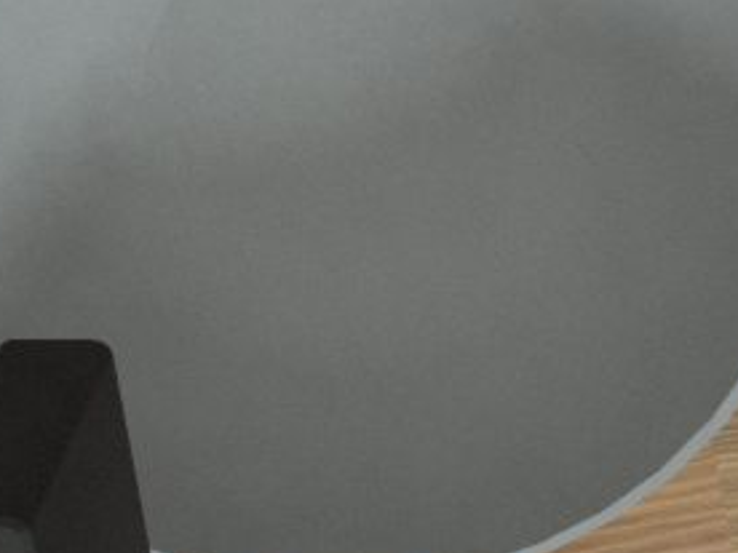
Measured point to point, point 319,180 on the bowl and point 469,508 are 3 inches apart.
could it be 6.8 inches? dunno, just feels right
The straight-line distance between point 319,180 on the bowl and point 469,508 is 3 inches.
